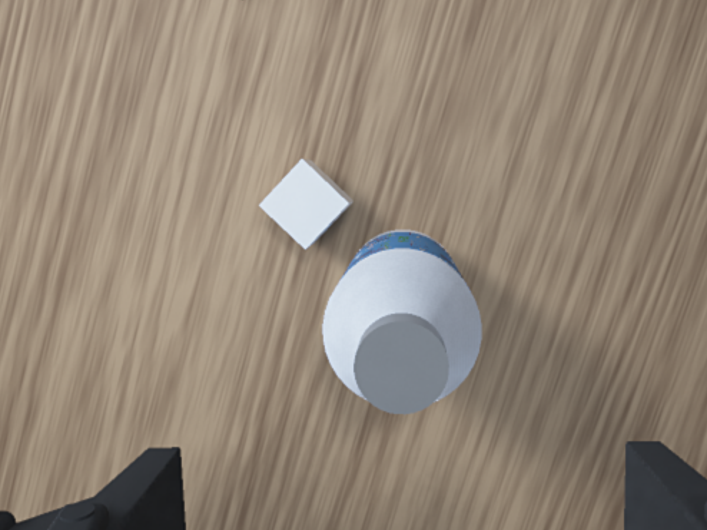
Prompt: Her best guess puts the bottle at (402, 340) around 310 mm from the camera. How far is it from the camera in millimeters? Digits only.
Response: 204

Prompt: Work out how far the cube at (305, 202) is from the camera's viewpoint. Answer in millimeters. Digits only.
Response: 328

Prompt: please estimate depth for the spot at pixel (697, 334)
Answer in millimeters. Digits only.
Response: 354

